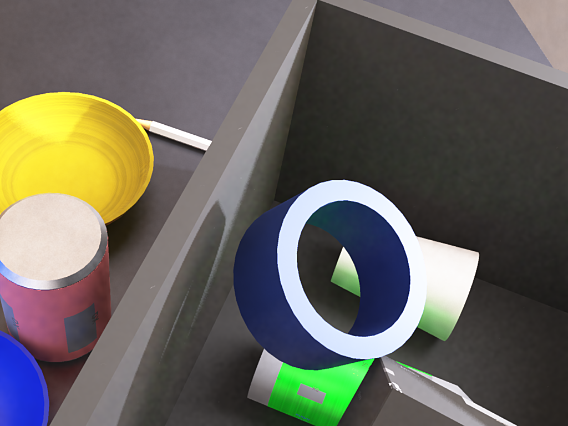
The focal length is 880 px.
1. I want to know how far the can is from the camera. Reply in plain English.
The depth is 21.3 in.
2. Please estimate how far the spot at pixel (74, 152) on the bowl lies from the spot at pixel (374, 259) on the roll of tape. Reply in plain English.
Around 12.6 in, point to point.
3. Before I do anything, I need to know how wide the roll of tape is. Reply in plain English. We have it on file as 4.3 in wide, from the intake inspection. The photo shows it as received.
That's given as 4.3 in.
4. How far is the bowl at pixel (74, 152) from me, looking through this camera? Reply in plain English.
The camera is 28.6 in from the bowl at pixel (74, 152).
